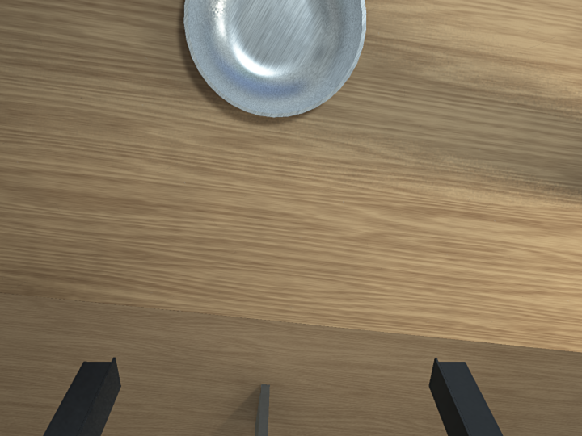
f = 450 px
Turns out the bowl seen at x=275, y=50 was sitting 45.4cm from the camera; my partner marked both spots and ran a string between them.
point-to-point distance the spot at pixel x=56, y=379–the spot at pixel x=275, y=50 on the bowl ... 213.9cm
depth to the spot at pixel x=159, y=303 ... 60.1cm
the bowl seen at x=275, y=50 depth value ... 45.4cm
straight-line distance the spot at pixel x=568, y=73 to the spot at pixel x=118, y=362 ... 205cm
